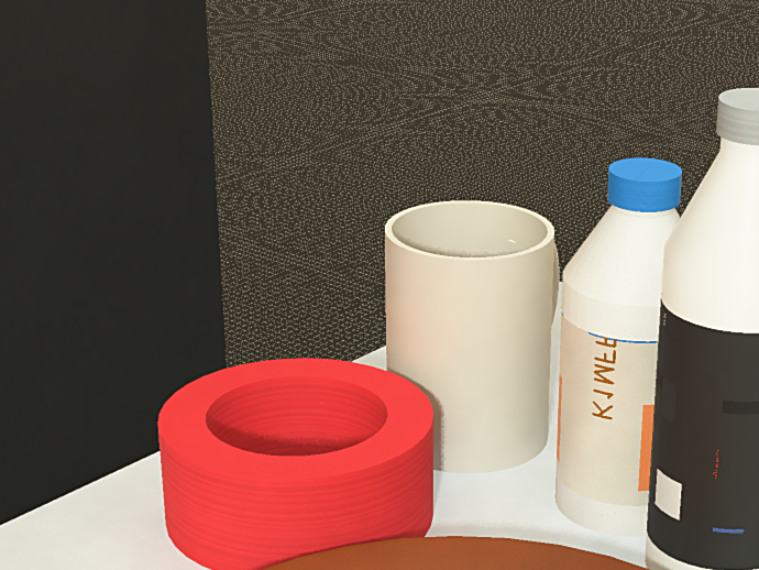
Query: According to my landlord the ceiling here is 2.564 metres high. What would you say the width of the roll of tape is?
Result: 0.111 metres
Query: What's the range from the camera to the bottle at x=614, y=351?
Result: 0.736 metres
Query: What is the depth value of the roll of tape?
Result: 0.712 metres
